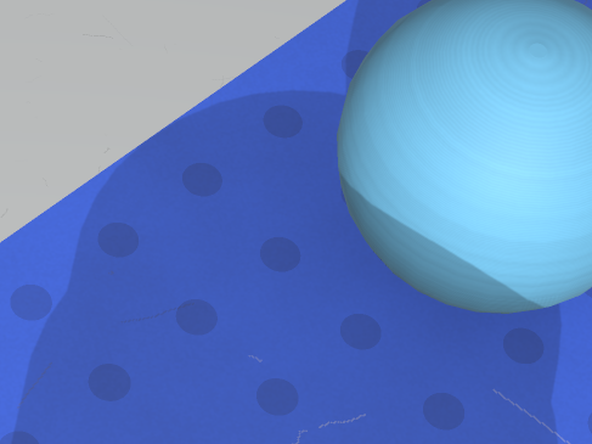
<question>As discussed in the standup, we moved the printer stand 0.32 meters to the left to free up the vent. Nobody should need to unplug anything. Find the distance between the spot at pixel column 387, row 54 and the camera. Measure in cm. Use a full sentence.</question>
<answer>The camera sees the spot at pixel column 387, row 54 at a depth of 43.3 centimeters.</answer>
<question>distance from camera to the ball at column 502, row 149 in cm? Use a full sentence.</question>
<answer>The camera depth at the ball at column 502, row 149 is 41.7 centimeters.</answer>
